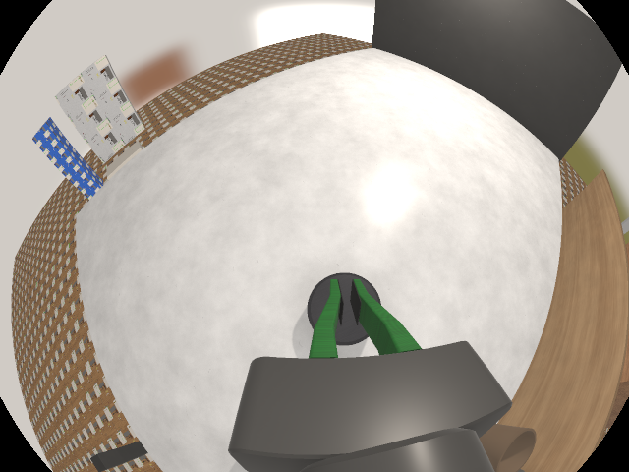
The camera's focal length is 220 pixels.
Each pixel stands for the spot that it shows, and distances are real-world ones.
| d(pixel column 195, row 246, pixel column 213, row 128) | 321mm |
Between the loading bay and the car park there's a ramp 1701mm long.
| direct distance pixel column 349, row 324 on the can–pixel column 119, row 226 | 483mm |
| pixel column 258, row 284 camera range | 283mm |
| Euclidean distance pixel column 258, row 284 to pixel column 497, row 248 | 397mm |
